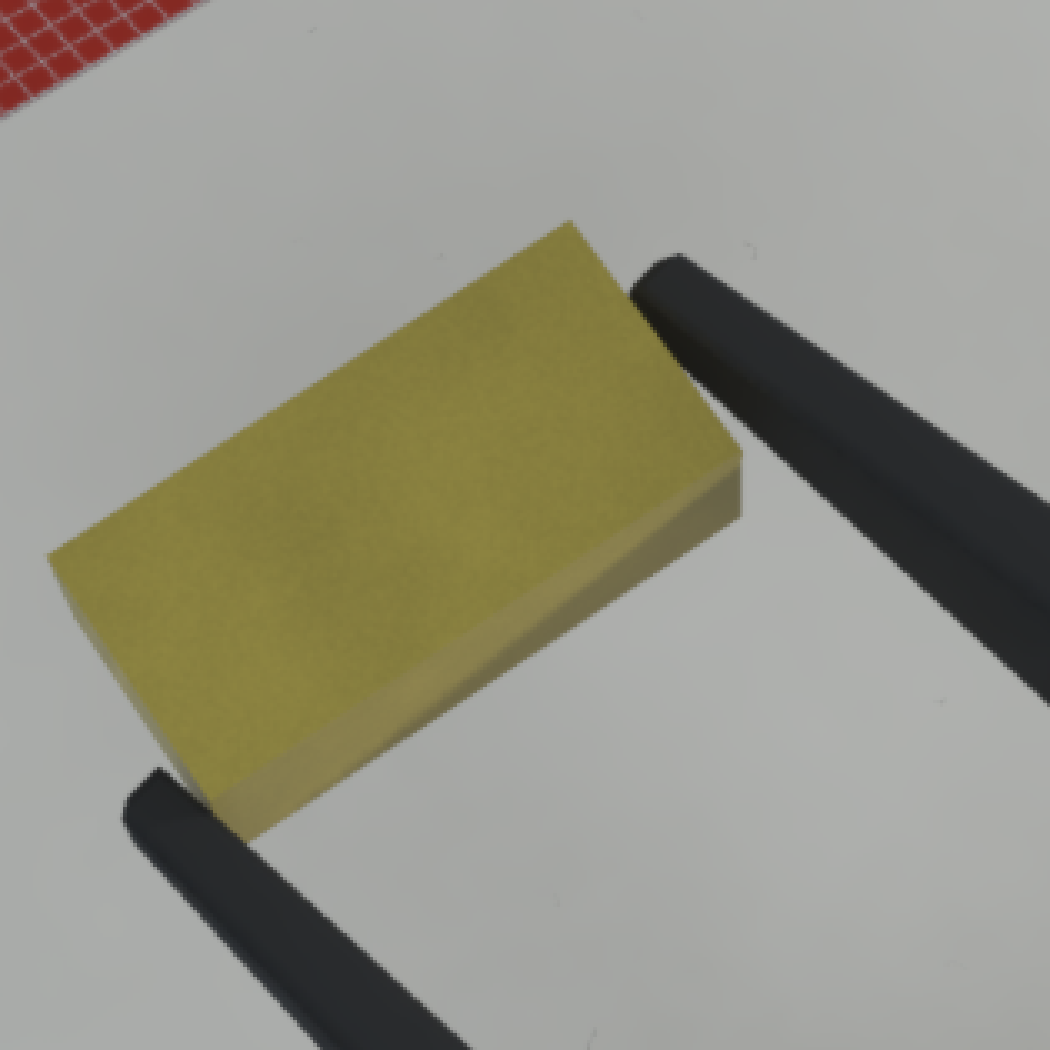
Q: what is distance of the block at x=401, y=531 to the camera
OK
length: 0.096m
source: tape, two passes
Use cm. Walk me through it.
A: Physical size = 9.6 cm (given)
Opposite edges: (134, 708), (668, 354)
Size in pixels = √((668 − 134)² + (708 − 354)²) = 641 px
Focal length ≈ 4230 px
Distance = focal length × physical size / size in pixels = 4230 × 9.6 / 641 = 63.4 cm
